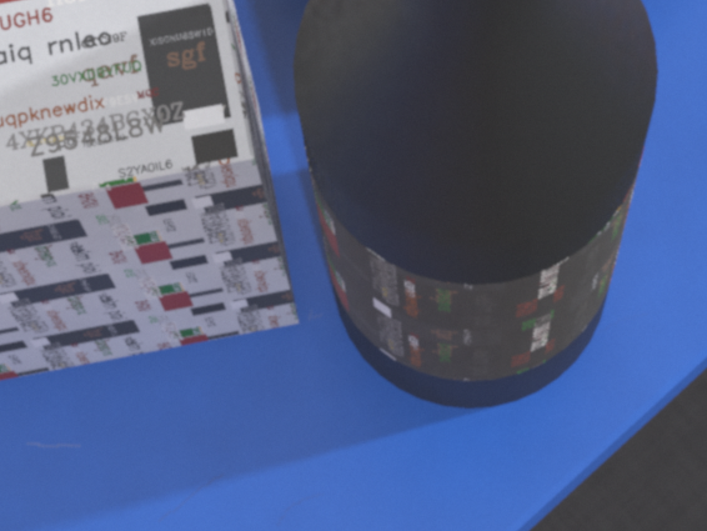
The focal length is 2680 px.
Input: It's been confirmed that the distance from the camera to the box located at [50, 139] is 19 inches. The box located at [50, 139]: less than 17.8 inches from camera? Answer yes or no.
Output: No.
